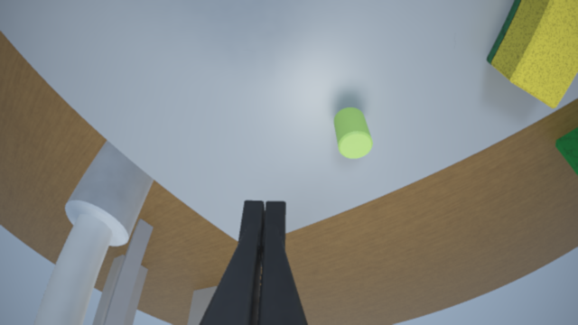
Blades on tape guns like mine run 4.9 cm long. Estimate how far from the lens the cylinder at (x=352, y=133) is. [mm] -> ~171 mm.
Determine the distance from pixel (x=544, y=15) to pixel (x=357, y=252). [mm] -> ~2139 mm.
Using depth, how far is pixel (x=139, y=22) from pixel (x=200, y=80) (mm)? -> ~59 mm.
